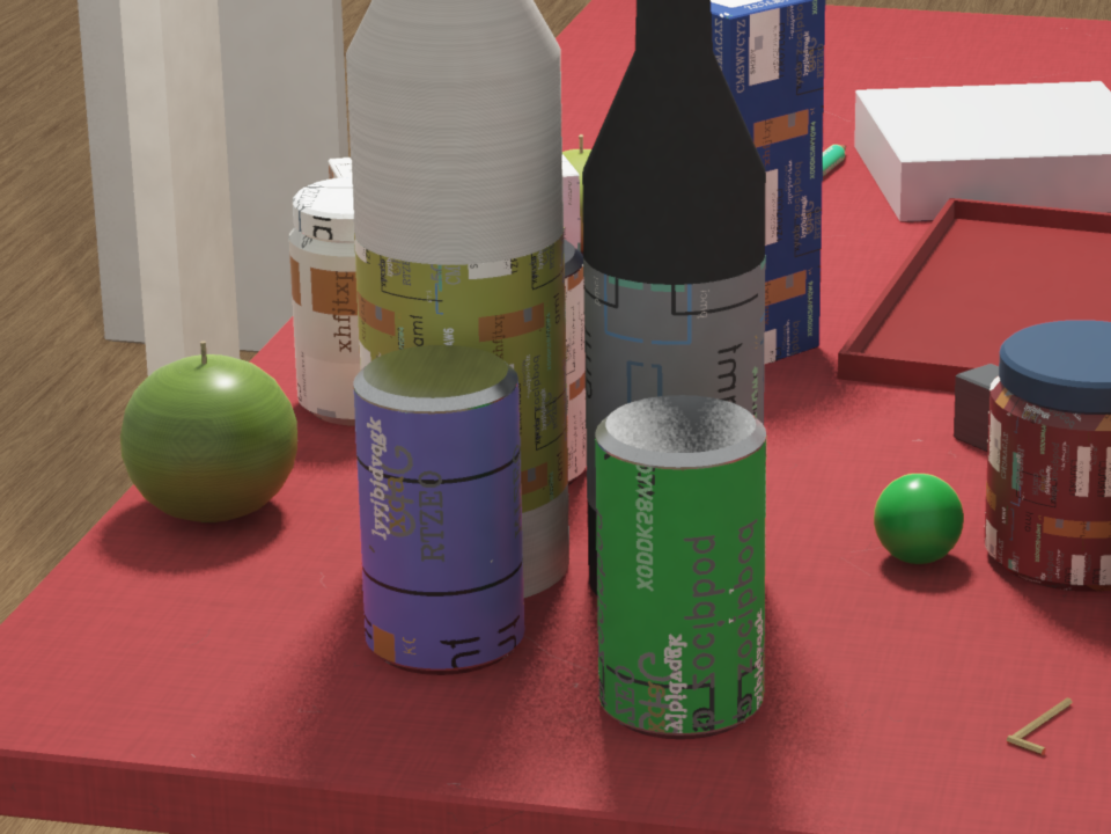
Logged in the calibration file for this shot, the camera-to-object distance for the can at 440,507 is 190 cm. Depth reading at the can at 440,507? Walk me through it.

Depth ~ 190.0 cm (from the question)
So the depth is 190.0 cm.
